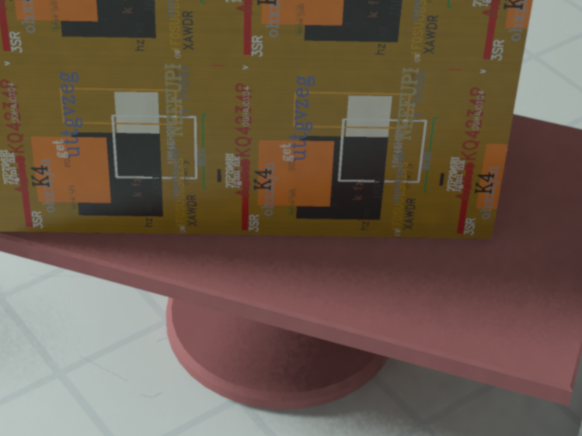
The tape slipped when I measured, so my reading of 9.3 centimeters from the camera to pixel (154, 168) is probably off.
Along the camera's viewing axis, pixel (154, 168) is 40.9 centimeters out.
